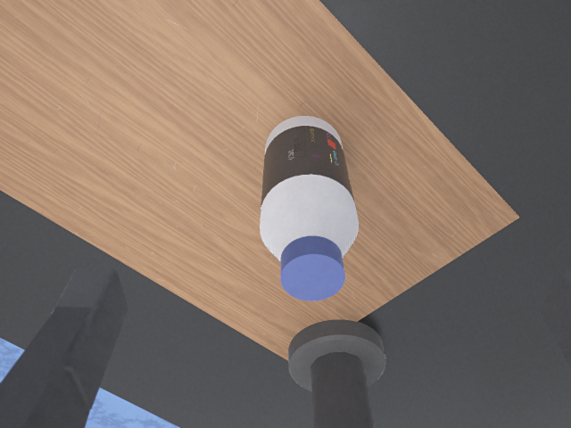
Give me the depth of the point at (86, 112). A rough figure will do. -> 29 cm
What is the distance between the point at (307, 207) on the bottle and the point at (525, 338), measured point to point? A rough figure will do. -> 32 cm
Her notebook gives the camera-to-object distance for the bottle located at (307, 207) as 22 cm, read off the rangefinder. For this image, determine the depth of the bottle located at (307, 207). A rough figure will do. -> 22 cm
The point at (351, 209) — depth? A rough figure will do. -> 23 cm
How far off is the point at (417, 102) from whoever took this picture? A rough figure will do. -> 29 cm
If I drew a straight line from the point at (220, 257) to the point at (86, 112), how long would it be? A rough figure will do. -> 14 cm
